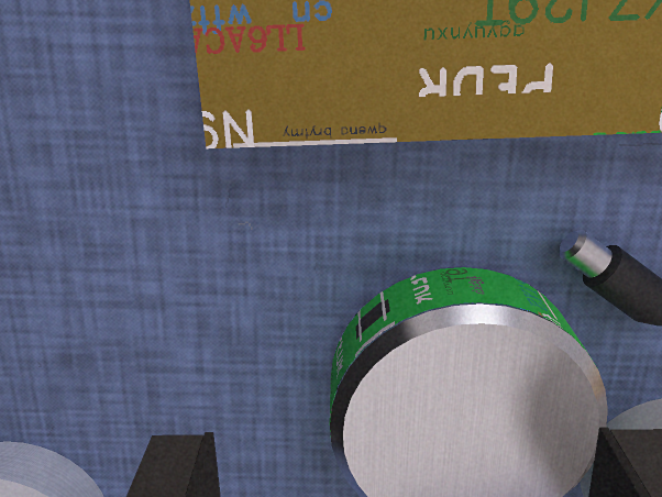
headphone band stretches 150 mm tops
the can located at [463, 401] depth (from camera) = 192 mm
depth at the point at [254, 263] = 214 mm
